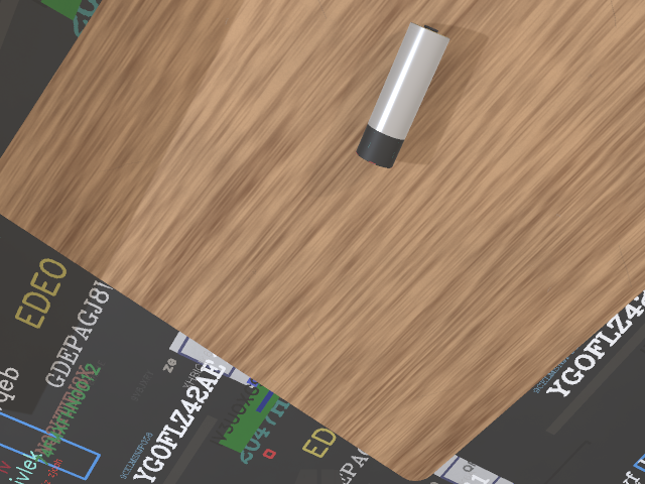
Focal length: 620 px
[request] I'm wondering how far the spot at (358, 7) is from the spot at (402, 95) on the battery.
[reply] 1.9 in.
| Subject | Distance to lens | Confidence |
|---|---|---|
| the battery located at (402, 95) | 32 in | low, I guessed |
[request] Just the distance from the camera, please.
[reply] 12 in.
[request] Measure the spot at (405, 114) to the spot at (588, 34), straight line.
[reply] 4 in.
